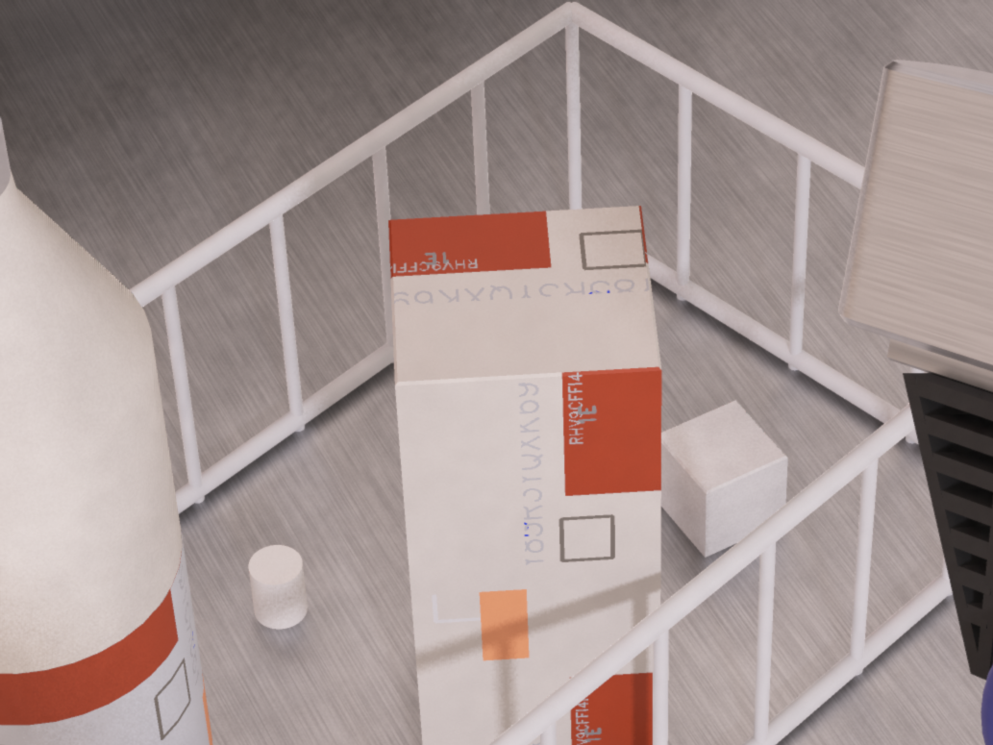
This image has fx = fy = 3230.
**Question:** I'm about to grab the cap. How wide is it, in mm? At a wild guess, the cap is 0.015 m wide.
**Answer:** About 18 mm

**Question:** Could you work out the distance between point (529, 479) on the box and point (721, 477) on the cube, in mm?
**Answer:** About 165 mm

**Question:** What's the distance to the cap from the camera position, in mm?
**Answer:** About 1084 mm

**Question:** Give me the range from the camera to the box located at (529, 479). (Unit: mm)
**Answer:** About 948 mm

